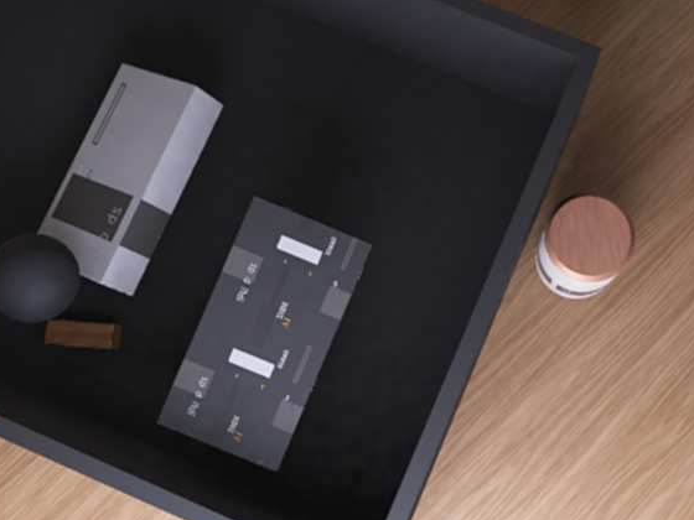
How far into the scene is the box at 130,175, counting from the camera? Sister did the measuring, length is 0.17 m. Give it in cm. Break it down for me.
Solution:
Real size ~ 17.0 cm, as given
Edge pixels: (80, 272), (173, 79)
Size in pixels = sqrt((173 - 80)**2 + (272 - 79)**2) = 214 px
Focal length ~ 1140 px
Depth = focal length * real size / size in pixels = 1140 * 17.0 / 214 = 90.6 cm
